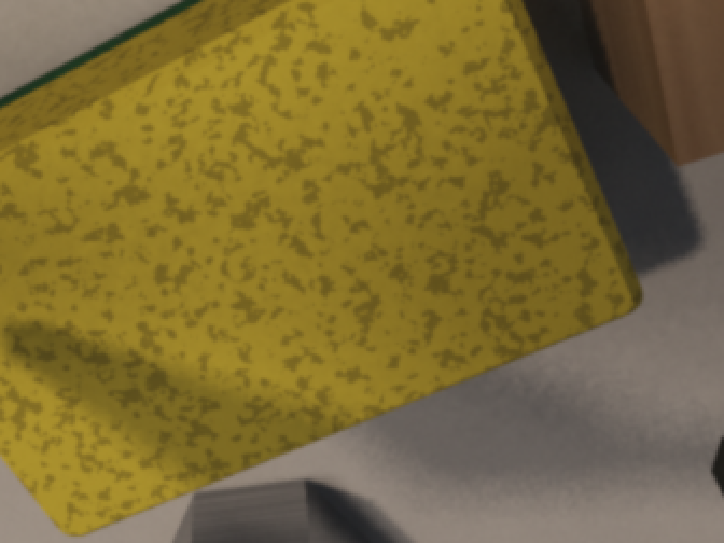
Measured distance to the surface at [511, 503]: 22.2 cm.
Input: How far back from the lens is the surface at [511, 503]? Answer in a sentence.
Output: Seen from the camera, the surface at [511, 503] lies at a depth of 22.2 cm.
